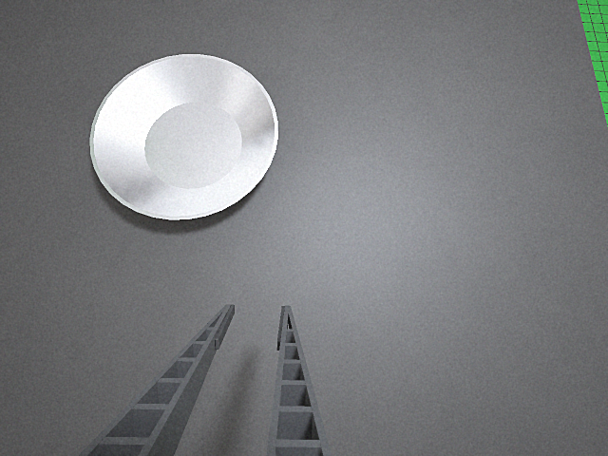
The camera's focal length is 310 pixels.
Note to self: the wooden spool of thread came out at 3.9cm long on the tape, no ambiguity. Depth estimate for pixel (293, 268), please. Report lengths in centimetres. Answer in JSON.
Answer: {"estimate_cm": 25}
